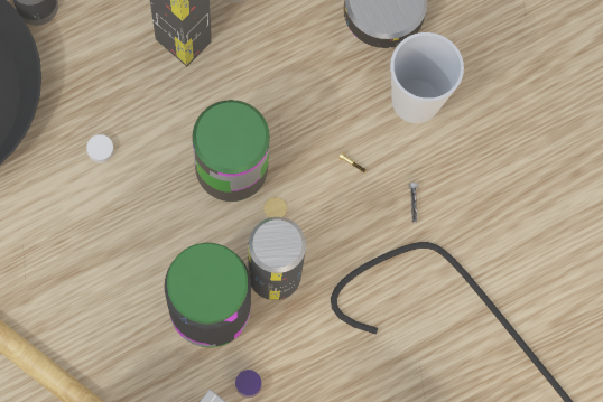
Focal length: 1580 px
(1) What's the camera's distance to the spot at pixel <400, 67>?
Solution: 5.2 feet
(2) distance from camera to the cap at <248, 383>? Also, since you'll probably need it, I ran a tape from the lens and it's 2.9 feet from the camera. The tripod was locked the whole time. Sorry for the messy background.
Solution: 2.9 feet
